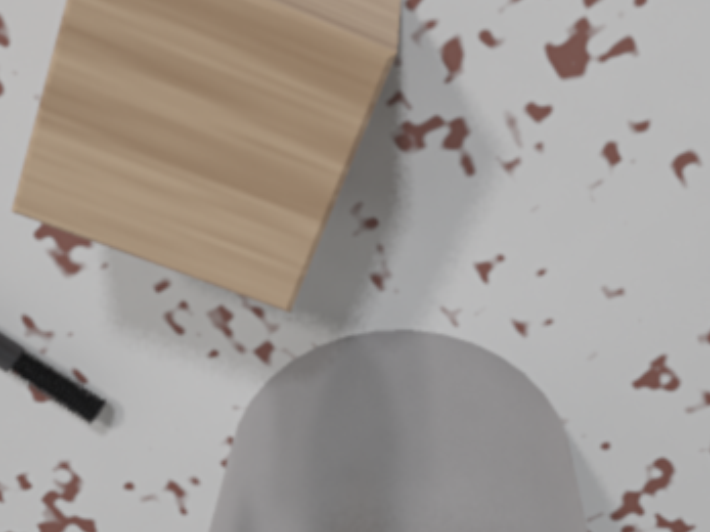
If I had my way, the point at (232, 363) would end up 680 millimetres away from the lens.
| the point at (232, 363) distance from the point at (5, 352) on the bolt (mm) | 41 |
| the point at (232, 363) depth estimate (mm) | 214 |
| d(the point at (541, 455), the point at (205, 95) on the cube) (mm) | 85 |
